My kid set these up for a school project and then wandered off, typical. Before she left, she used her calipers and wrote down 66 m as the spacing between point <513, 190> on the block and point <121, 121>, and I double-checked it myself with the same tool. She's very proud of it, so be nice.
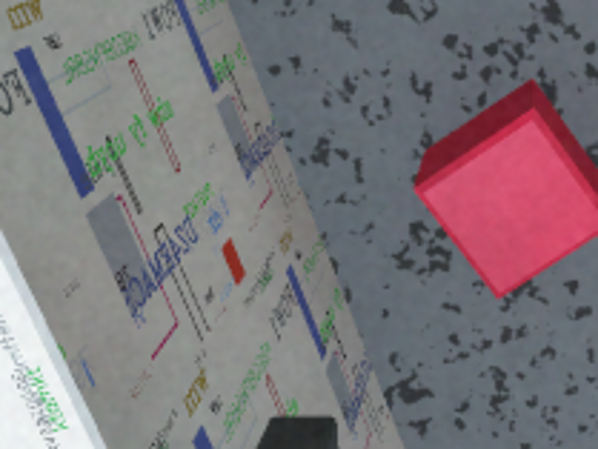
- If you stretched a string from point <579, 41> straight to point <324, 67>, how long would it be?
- 49 mm
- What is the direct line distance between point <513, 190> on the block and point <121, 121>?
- About 66 mm, going by the photo. Is 66 m a typo?
